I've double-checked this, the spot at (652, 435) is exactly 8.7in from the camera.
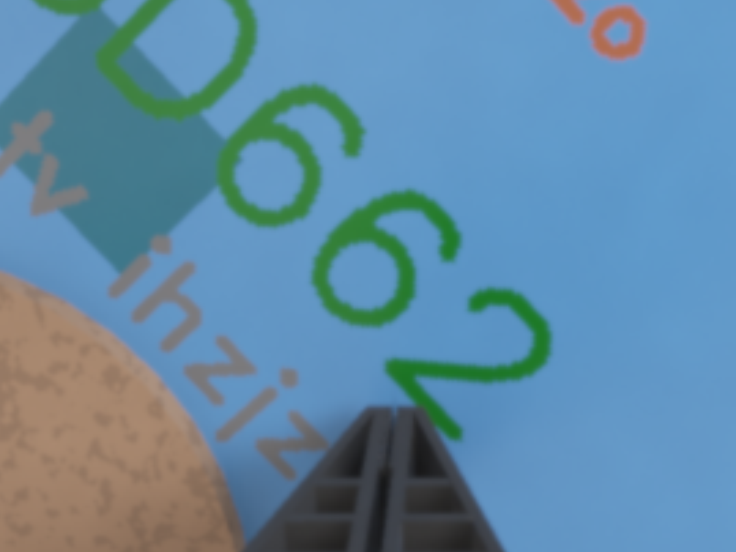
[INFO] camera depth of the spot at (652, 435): 8.7in
